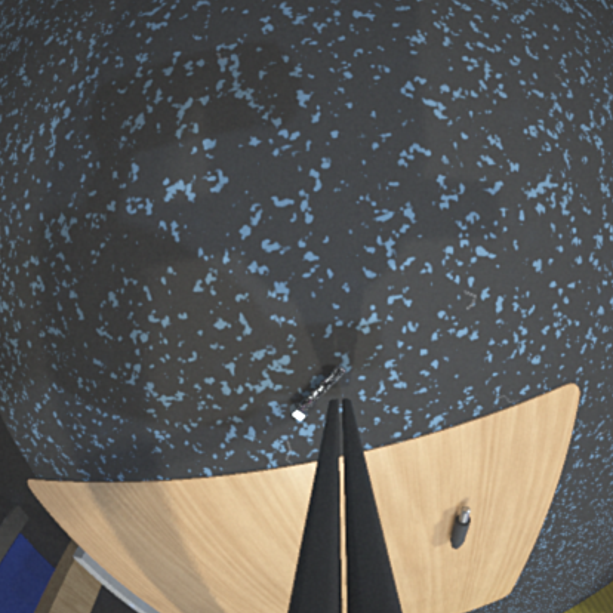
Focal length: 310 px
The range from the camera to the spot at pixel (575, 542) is 16 centimetres.
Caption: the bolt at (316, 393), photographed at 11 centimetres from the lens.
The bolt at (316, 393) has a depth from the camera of 11 centimetres.
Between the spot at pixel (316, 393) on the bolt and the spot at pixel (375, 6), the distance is 15 centimetres.
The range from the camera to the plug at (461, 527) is 13 centimetres.
